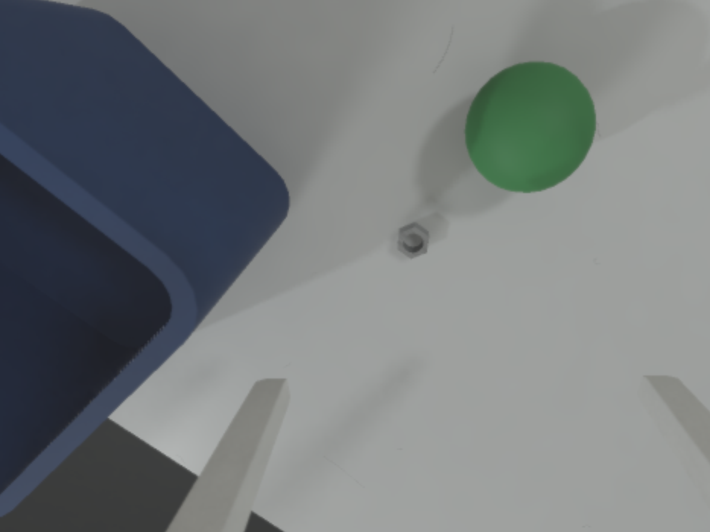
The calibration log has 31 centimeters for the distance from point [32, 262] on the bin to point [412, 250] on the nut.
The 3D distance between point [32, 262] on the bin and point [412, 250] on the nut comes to 31 centimeters.
